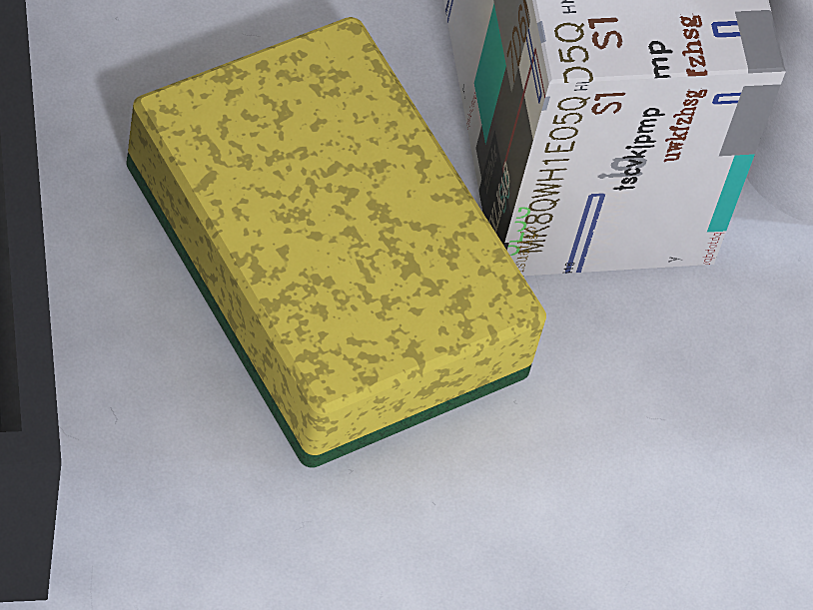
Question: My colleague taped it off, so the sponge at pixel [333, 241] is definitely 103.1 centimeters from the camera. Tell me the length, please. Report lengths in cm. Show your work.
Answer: Depth = 103.1 cm (given)
Edge pixels: (231, 61), (439, 414)
Size in pixels = √((439 − 231)² + (414 − 61)²) = 410 px
Focal length ≈ 3770 px
Actual size = depth × size in pixels / focal length = 103.1 × 410 / 3770 = 11.2 cm
